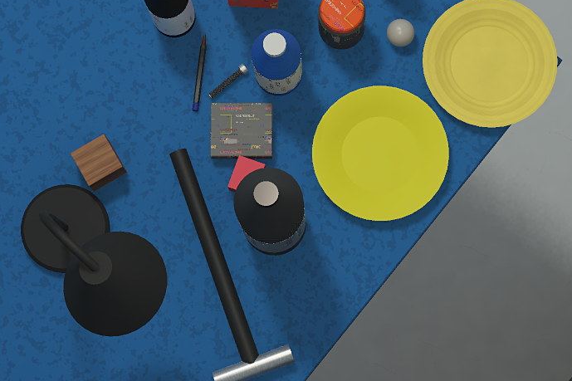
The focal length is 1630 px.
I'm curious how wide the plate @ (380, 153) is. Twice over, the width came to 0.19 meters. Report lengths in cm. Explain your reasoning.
True size ≈ 19.0 cm (from the question)
There's nothing to calculate: the width is 19.0 cm.
